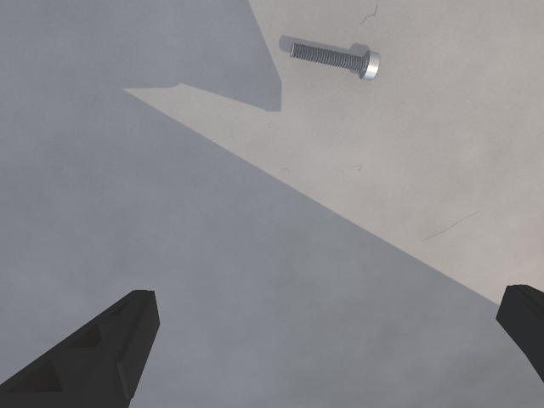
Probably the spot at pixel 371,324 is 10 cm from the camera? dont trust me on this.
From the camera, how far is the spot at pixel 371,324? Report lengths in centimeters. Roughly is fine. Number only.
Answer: 22
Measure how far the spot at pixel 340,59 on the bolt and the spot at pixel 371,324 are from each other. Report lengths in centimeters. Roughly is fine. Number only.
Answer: 16
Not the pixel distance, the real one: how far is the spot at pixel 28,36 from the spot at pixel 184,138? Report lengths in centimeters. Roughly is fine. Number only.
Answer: 7
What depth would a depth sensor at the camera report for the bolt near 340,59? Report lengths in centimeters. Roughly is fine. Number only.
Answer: 14
